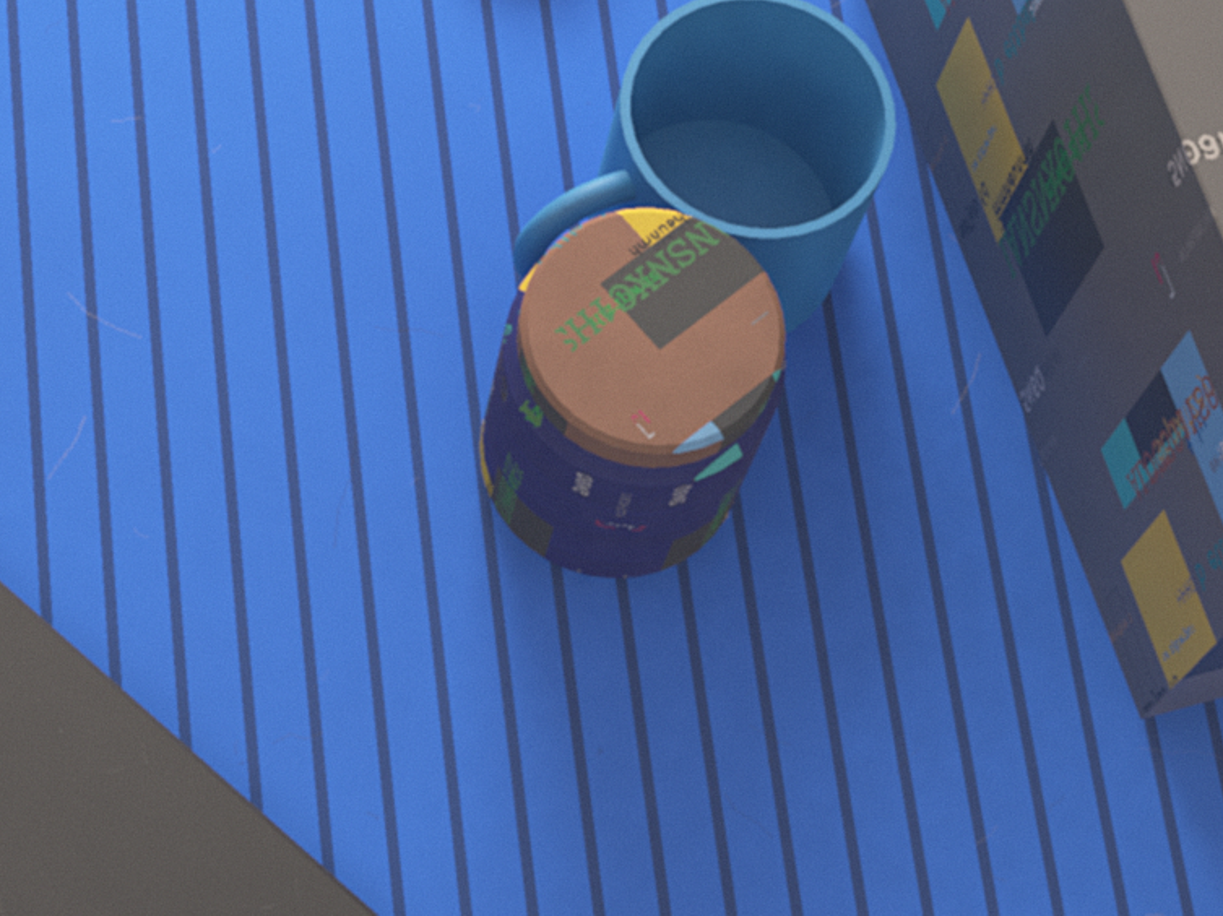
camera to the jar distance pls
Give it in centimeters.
90.5
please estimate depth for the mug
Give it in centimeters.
106
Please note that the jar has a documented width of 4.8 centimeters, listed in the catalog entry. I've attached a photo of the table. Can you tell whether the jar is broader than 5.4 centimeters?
No.
